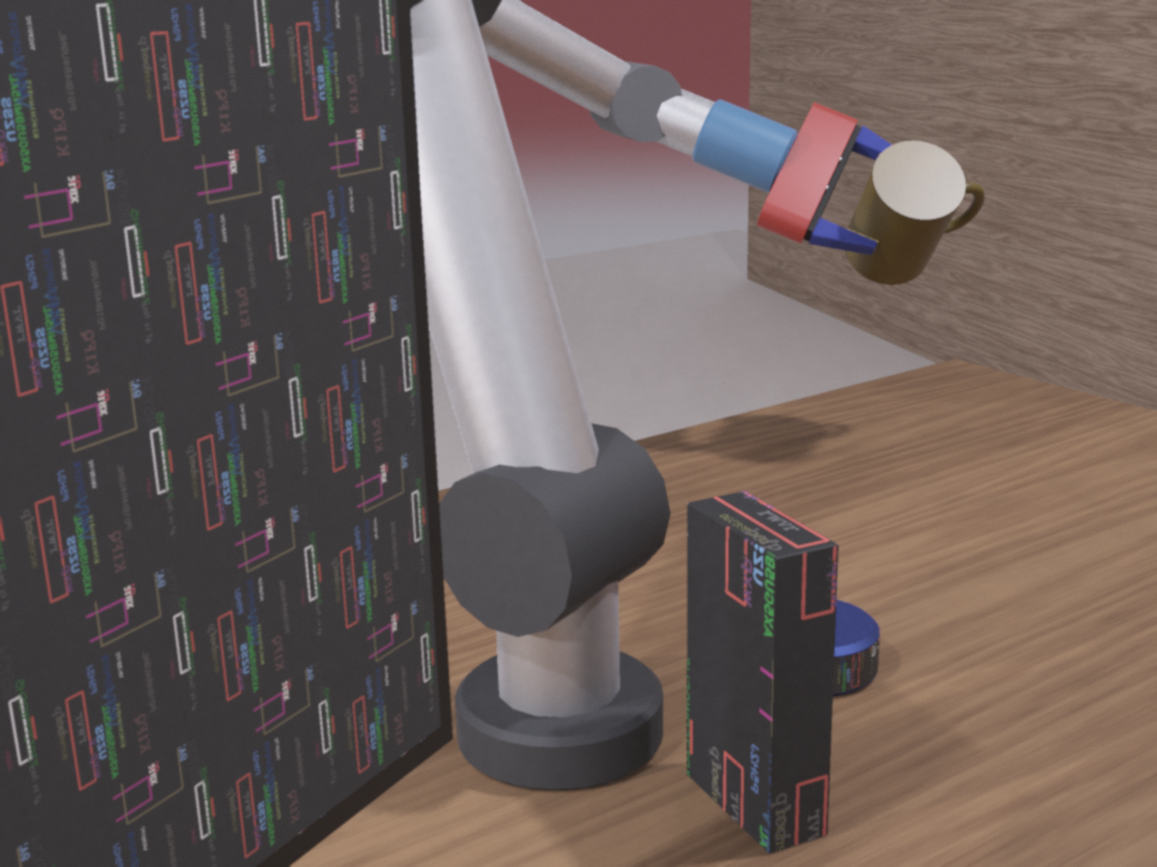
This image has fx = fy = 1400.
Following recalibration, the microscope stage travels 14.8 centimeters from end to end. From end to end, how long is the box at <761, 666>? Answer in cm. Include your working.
Depth ≈ 74.5 cm
Endpoints: (762, 501), (762, 846)
Span in the image = 846 - 501 = 345 px
Physical span = depth · span in the image / focal length = 74.5 · 345 / 1400 = 18.4 cm
